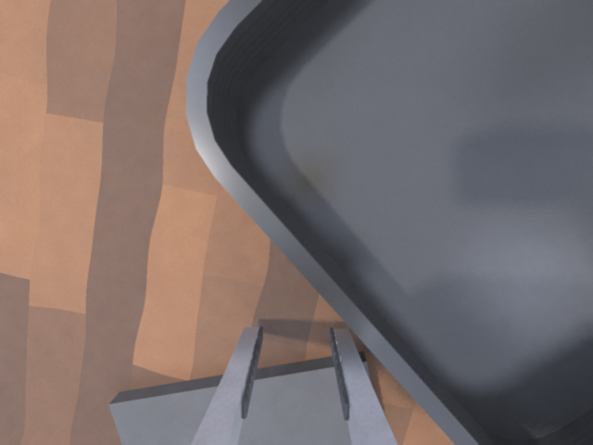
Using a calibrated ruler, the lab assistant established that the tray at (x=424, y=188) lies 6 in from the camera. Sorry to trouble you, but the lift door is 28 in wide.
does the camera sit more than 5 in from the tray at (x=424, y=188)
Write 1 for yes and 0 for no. 1
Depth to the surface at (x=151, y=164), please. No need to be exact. 6 in.
